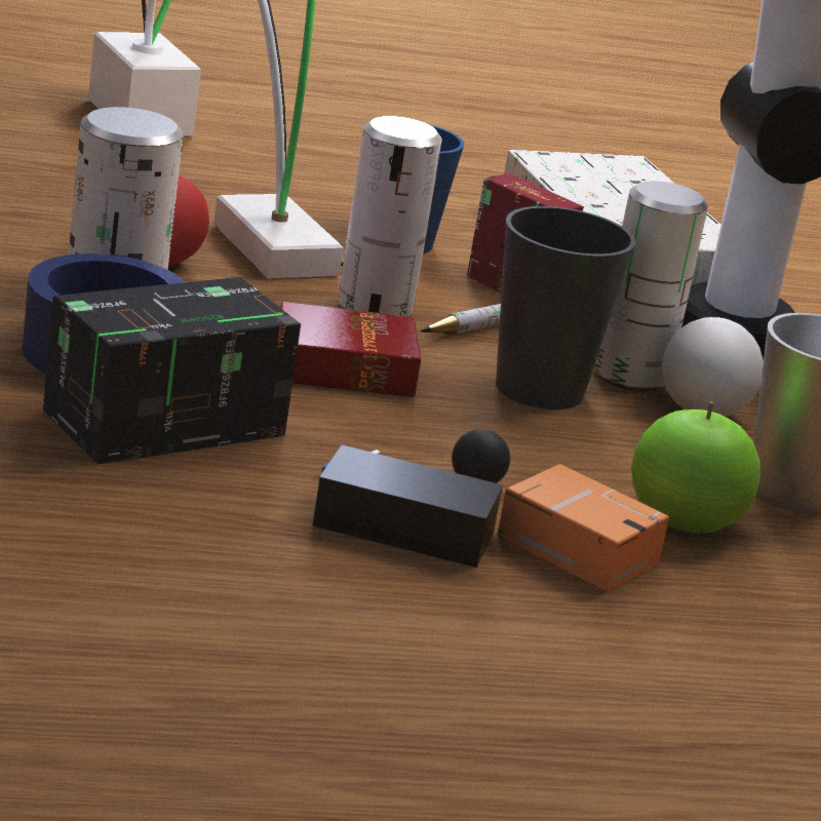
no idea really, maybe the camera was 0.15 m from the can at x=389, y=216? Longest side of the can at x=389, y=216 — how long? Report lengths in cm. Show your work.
Distance from the camera ≈ 147.6 cm
Edges: (375, 312), (404, 118)
Span in pixels = √((404 − 375)² + (312 − 118)²) = 196 px
Focal length ≈ 2180 px
Actual span = distance from the camera × span in pixels / focal length = 147.6 × 196 / 2180 = 13.3 cm
